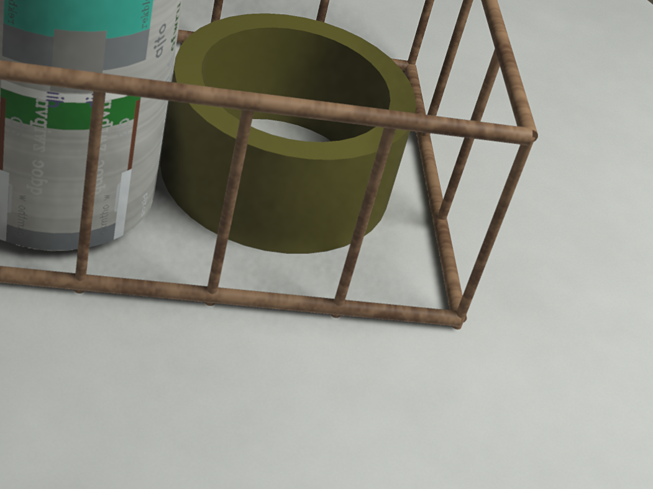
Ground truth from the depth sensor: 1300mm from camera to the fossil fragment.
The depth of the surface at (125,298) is 467mm.
